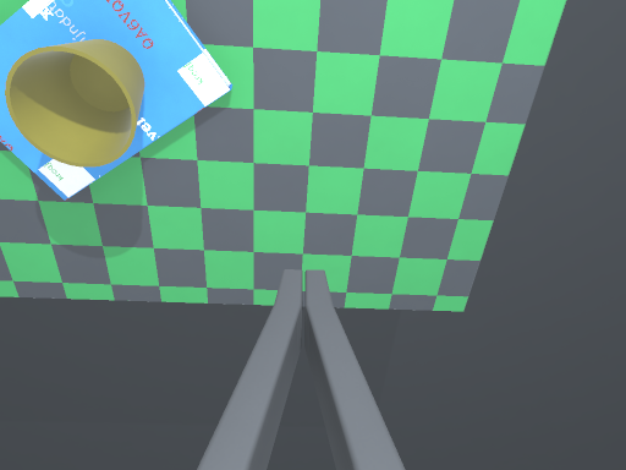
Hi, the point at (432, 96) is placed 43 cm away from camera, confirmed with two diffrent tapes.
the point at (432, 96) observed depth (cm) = 43
